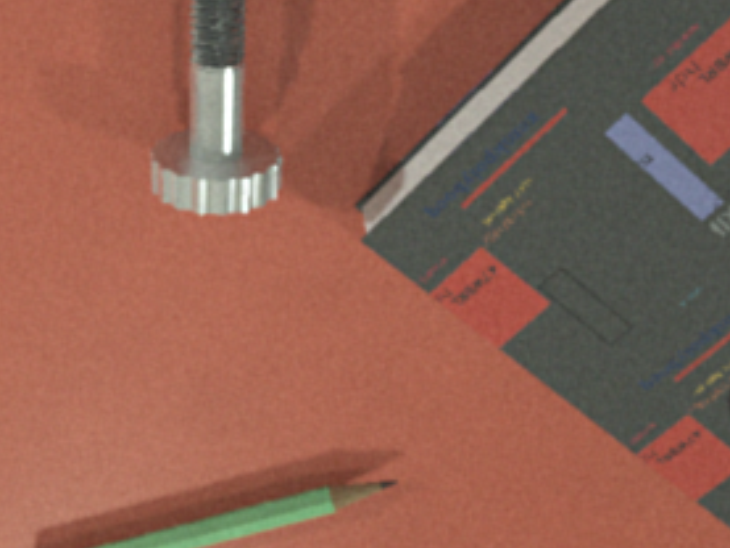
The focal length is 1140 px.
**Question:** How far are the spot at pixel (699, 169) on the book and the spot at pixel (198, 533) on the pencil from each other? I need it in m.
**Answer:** 0.215

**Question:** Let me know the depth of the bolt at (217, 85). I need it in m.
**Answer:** 0.31

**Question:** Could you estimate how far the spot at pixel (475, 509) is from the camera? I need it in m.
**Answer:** 0.433

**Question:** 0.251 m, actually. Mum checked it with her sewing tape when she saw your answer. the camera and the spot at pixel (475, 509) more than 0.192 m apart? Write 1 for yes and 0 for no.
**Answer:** 1

